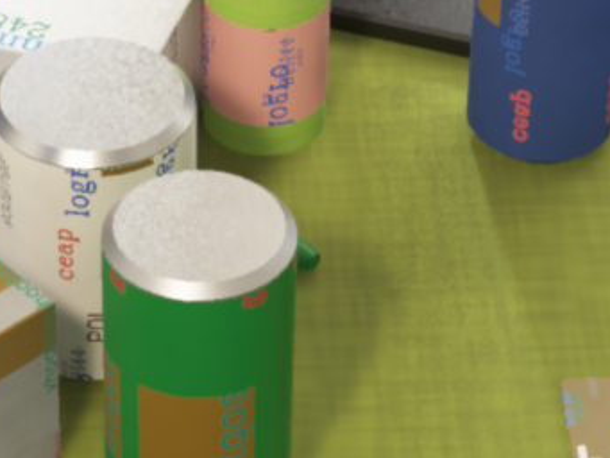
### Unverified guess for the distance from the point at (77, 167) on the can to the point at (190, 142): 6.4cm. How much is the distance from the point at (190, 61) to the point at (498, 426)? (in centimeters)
~20.8cm

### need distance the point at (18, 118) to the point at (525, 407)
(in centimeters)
~21.7cm

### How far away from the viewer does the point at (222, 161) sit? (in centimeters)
~135cm

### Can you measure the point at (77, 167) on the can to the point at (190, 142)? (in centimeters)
~4.8cm

